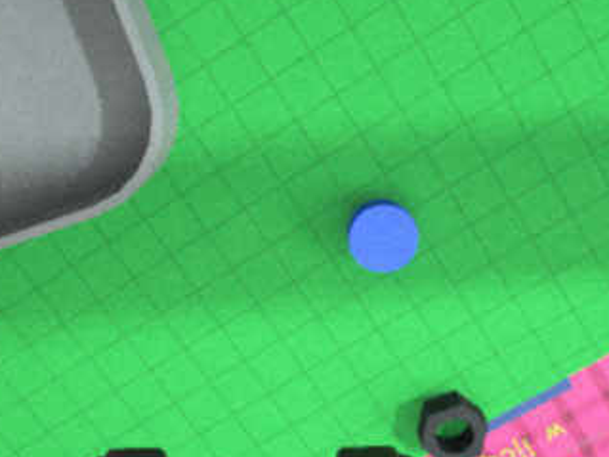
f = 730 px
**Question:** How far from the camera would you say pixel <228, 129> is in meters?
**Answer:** About 0.286 m

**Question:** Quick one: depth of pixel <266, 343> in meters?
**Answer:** About 0.308 m

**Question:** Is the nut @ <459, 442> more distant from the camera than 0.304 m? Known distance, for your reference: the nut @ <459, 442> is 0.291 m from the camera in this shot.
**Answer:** No

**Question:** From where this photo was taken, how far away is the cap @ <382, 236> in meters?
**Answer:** About 0.264 m

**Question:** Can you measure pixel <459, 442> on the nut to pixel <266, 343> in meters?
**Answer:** About 0.087 m

